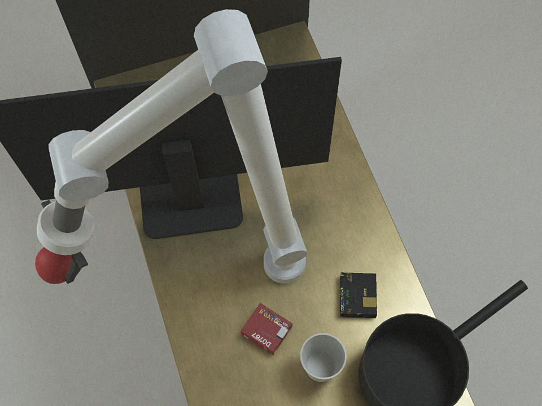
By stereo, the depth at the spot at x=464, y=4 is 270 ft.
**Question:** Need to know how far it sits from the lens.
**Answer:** That 270 ft doesn't fit this picture. I'd estimate 9.6 ft.

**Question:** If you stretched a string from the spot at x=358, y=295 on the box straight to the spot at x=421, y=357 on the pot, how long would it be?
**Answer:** 0.6 ft

